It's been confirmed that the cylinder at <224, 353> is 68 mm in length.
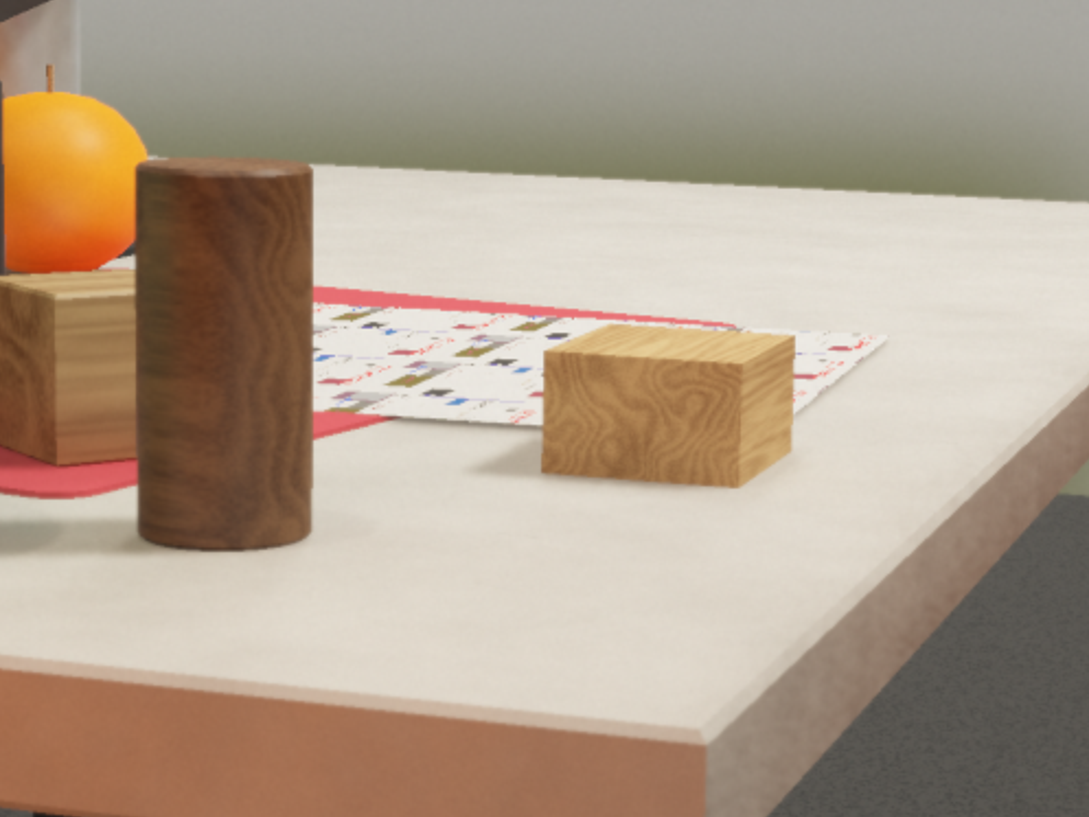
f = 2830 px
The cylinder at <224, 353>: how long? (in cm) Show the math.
Physical size = 6.8 cm (your figure)
Answer: 6.8 cm
